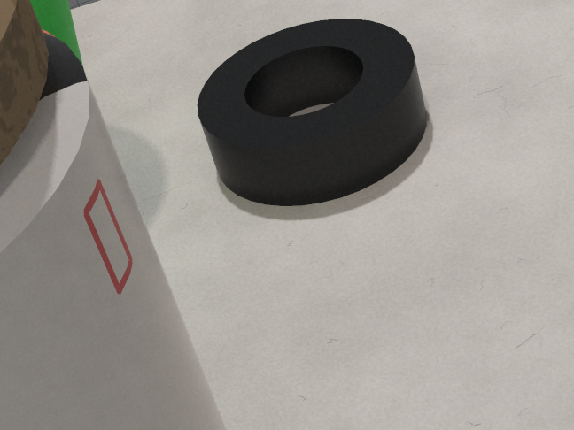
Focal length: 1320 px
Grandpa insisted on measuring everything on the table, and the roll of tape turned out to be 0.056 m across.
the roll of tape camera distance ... 0.328 m
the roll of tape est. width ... 0.056 m
